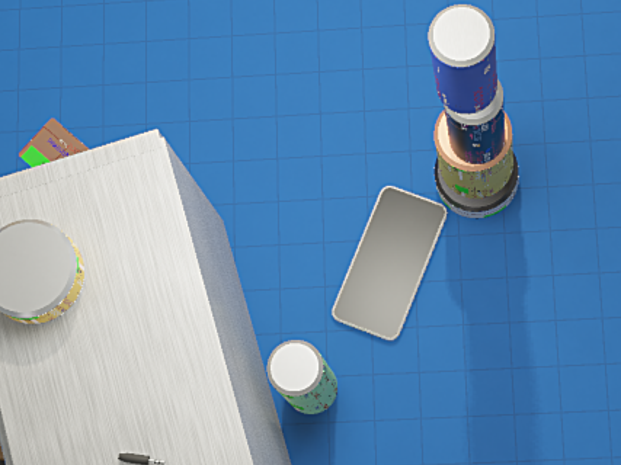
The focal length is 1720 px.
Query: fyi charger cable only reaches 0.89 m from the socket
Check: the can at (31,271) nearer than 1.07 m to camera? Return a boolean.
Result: false
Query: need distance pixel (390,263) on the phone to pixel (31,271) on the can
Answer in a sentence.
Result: They're about 0.43 m apart.
